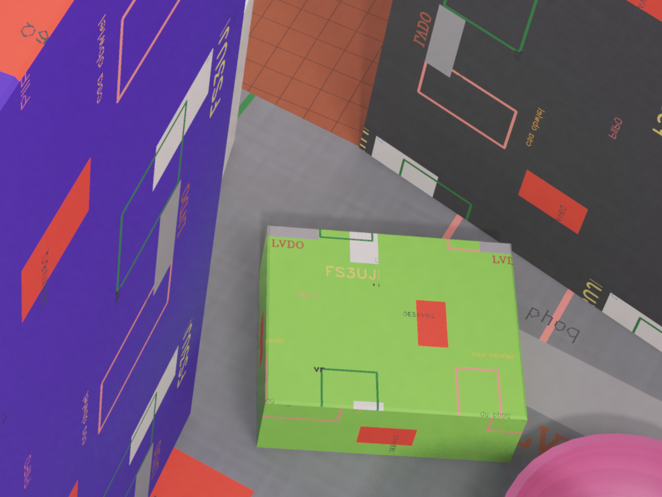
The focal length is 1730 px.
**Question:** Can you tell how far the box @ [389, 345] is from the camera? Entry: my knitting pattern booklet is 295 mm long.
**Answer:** About 551 mm from the camera.

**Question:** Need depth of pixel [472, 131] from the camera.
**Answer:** About 591 mm.

